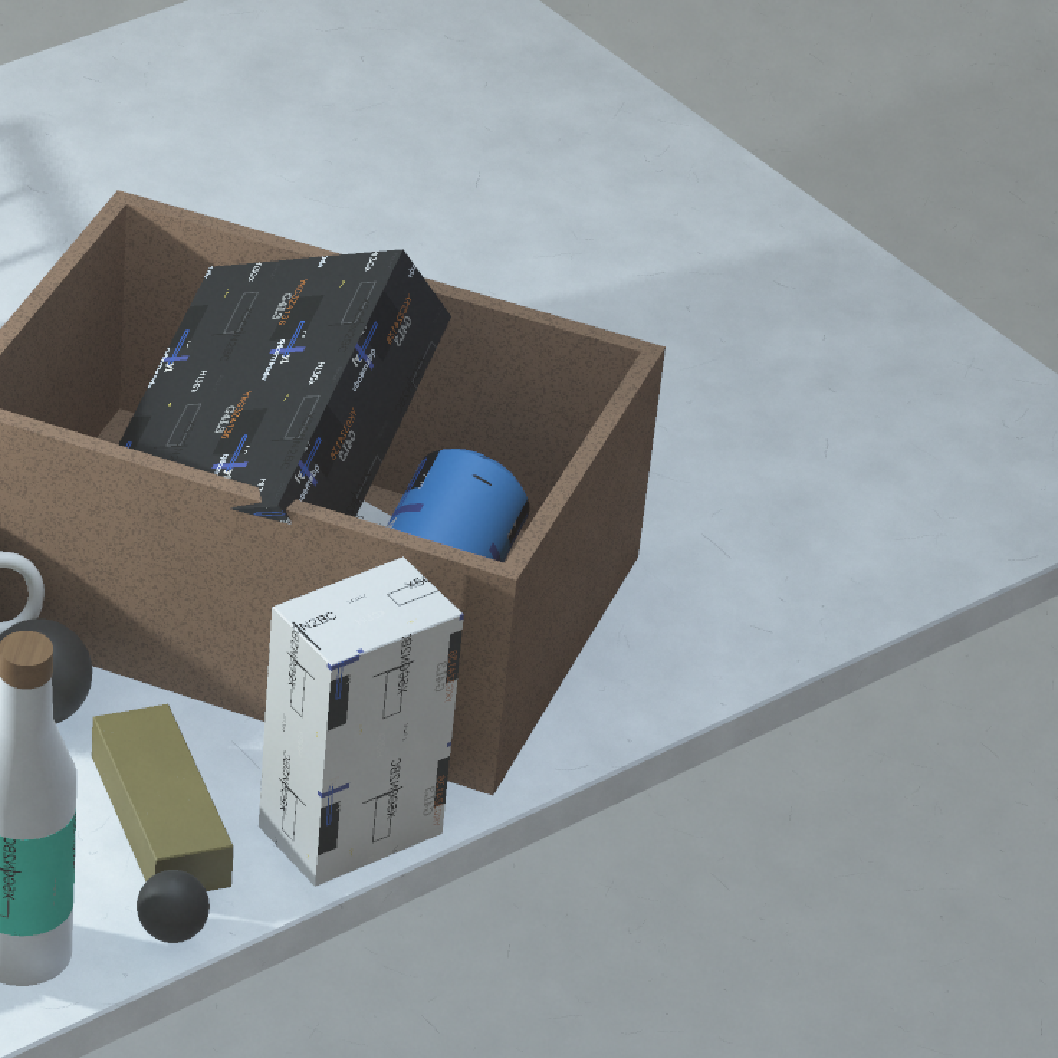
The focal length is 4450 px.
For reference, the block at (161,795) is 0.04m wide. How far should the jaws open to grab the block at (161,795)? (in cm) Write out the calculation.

Actual size = 4.0 cm (from the question)
So the width is 4.0 cm.
